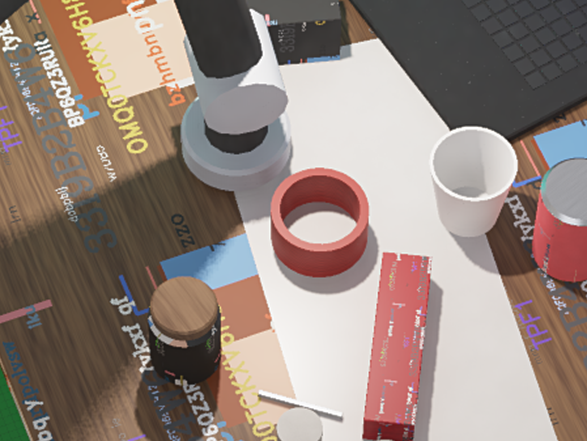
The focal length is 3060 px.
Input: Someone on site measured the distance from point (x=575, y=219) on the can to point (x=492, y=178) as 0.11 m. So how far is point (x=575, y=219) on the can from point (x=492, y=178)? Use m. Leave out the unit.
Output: 0.11
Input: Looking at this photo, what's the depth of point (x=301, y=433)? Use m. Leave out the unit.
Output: 2.12
